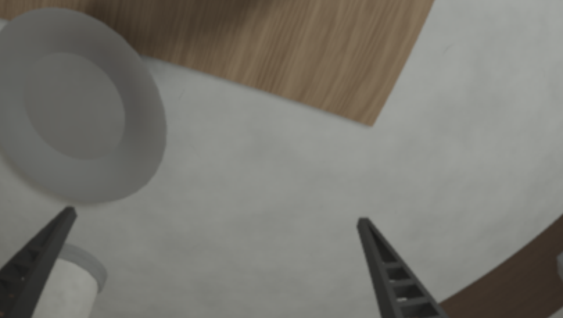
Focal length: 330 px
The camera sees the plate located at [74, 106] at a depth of 0.234 meters.
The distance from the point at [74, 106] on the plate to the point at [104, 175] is 0.069 meters.
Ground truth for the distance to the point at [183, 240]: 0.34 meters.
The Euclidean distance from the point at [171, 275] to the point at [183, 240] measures 0.074 meters.
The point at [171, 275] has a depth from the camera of 0.378 meters.
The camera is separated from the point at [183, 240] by 0.34 meters.
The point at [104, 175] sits 0.269 meters from the camera.
